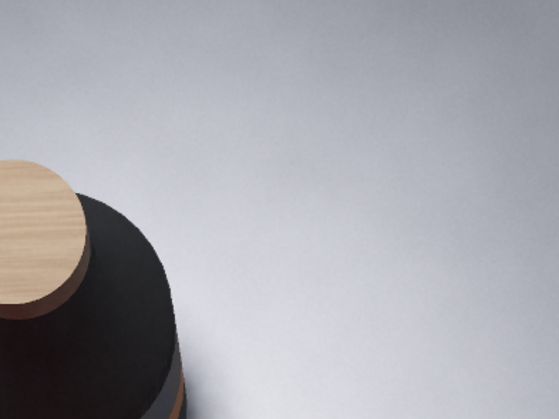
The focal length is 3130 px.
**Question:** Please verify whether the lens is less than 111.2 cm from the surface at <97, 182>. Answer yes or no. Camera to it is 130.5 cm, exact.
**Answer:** no

